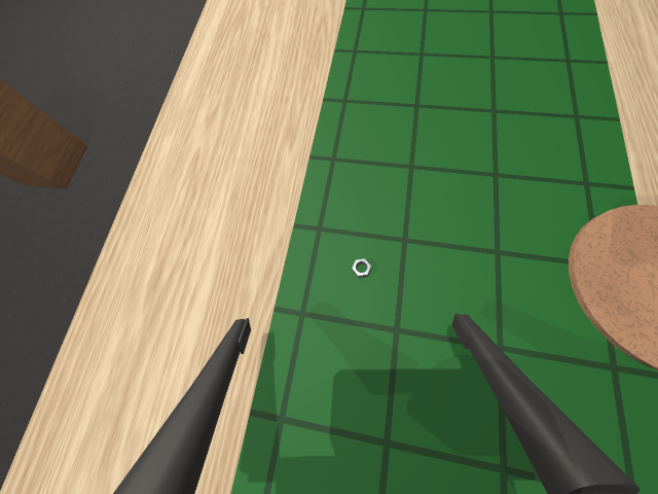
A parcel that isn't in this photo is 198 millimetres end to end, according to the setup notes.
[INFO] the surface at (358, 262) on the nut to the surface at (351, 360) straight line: 54 millimetres
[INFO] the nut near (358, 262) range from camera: 162 millimetres
